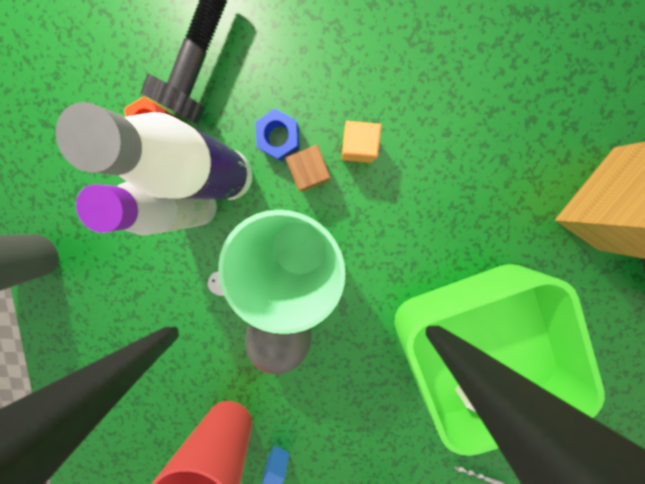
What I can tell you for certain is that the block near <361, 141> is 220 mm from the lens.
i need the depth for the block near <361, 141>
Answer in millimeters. 220
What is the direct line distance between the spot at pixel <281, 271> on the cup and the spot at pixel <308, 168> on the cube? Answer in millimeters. 111
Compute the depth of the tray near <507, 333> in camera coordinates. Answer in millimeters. 277
